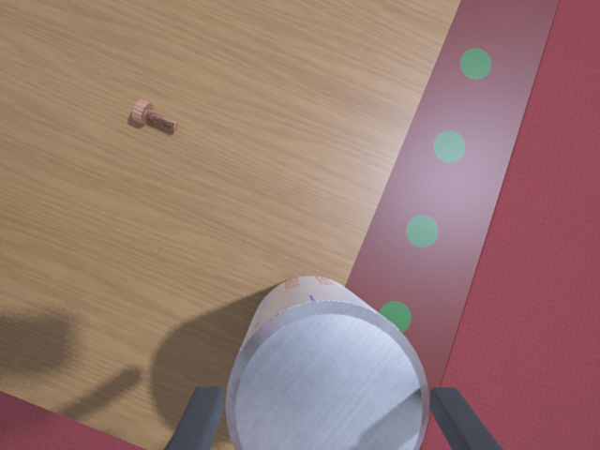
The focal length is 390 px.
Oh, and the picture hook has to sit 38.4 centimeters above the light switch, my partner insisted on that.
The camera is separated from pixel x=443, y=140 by 25.6 centimeters.
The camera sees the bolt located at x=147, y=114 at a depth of 23.9 centimeters.
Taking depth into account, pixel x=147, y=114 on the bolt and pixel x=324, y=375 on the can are 18.8 centimeters apart.
